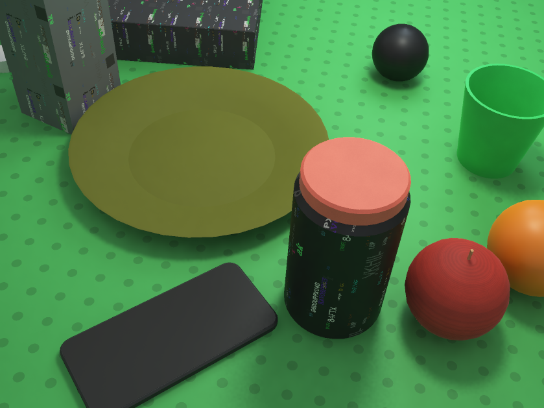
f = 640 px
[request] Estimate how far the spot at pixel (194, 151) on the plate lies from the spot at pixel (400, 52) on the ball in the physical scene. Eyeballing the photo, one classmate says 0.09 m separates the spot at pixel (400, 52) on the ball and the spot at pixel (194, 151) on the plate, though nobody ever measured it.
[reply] 0.26 m
